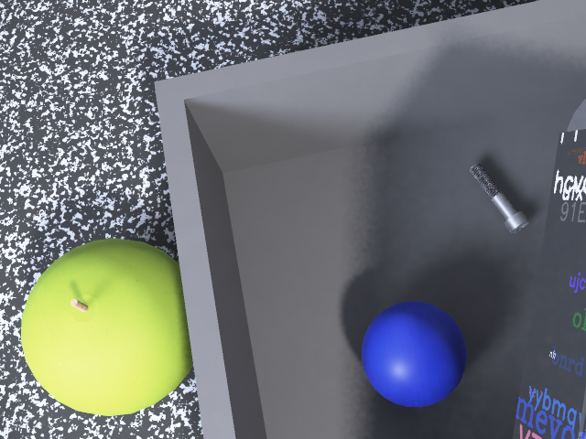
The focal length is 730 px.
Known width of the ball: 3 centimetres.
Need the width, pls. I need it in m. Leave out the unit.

0.03

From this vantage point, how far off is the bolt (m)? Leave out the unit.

0.244

